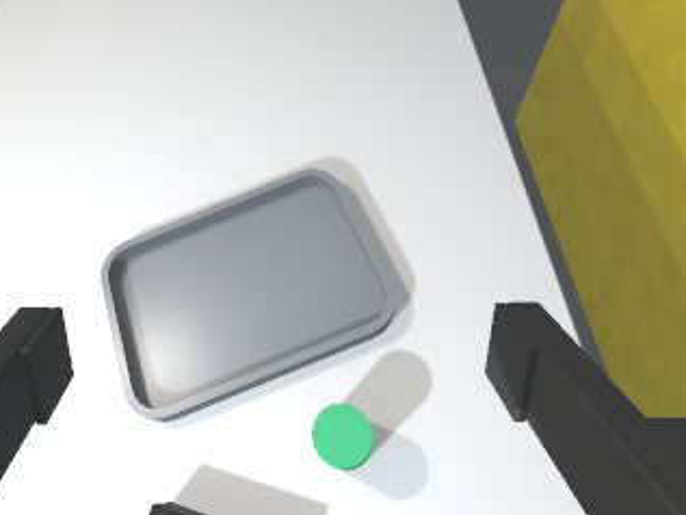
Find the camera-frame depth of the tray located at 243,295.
16.2 inches
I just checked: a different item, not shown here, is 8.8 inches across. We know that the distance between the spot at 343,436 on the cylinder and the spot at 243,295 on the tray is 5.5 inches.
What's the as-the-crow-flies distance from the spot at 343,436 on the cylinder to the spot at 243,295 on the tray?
5.5 inches
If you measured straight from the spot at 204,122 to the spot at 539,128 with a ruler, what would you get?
38.2 inches
